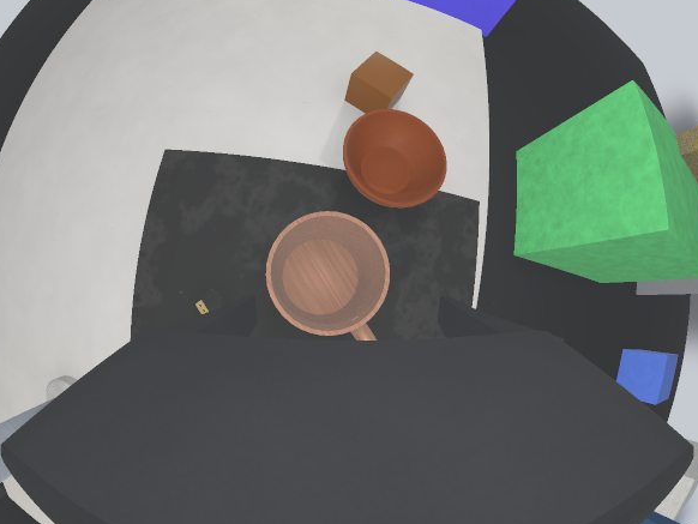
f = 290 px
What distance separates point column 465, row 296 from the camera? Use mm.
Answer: ~300 millimetres.
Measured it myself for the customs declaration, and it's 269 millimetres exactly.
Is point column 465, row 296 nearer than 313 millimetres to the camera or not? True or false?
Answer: True.
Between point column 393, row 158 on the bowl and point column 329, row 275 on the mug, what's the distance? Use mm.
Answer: ~128 millimetres.
